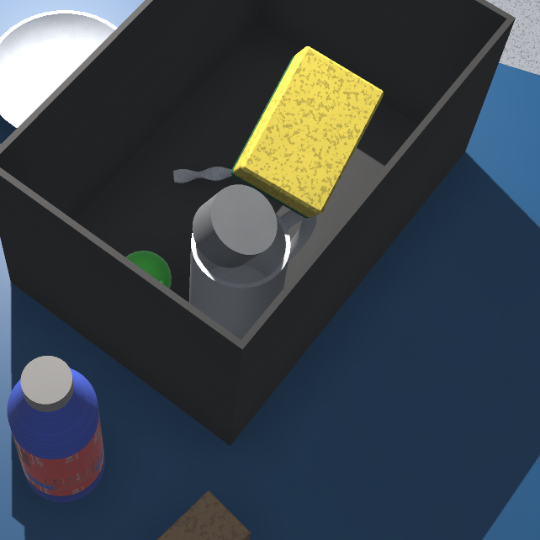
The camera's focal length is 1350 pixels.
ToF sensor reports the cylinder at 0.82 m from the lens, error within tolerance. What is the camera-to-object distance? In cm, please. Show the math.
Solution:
Depth = 82.0 cm (as stated)
Answer: 82.0 cm
